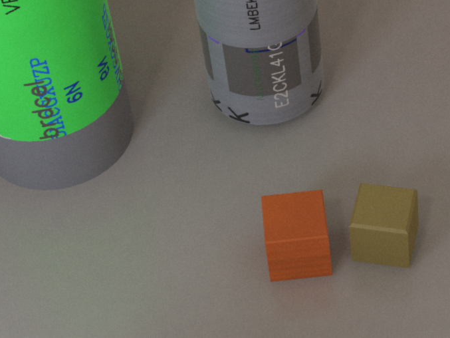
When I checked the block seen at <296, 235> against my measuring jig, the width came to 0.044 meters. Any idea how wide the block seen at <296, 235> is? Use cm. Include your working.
Physical size = 4.4 cm (from the question)
Answer: 4.4 cm
